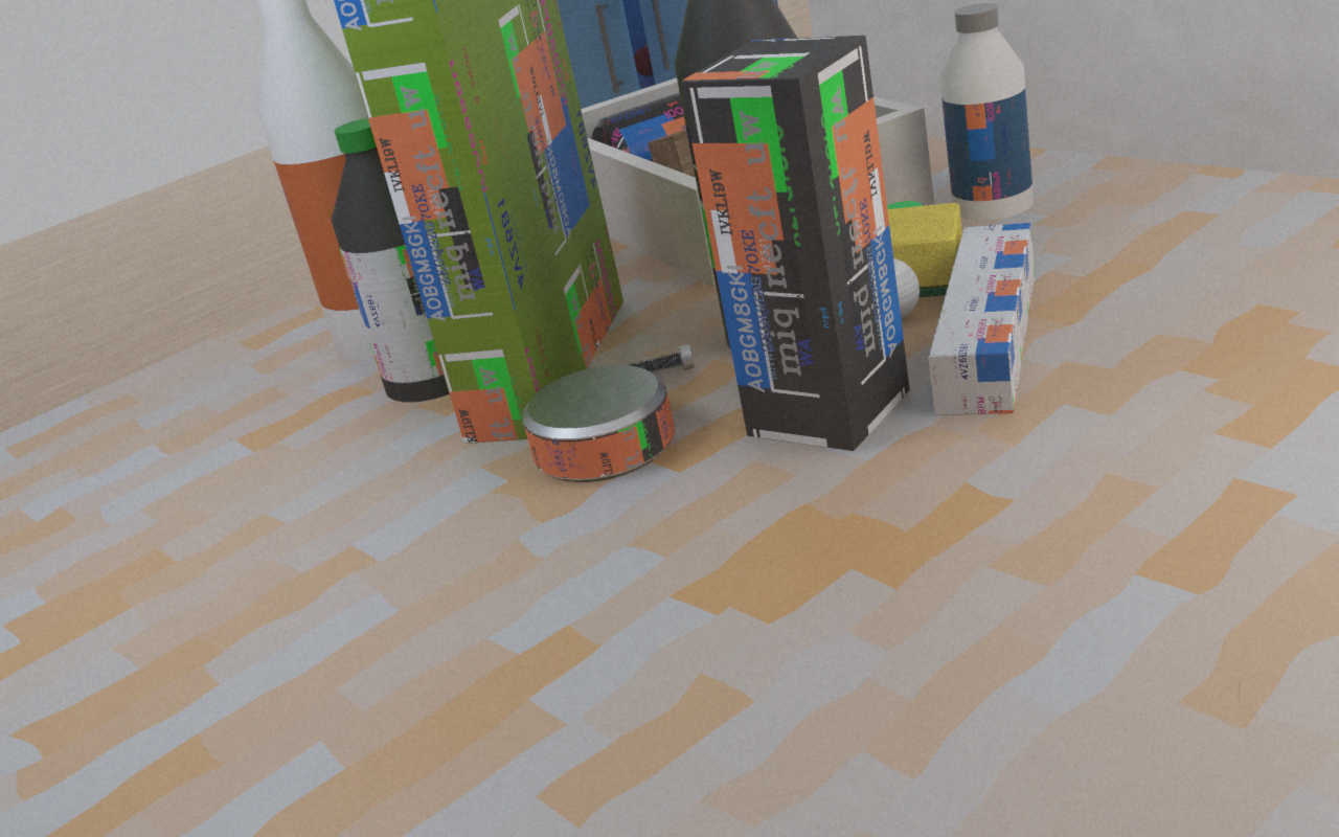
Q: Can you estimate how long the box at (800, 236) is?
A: 21.9 cm
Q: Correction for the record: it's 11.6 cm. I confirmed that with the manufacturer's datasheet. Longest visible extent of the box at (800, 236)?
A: 11.6 cm
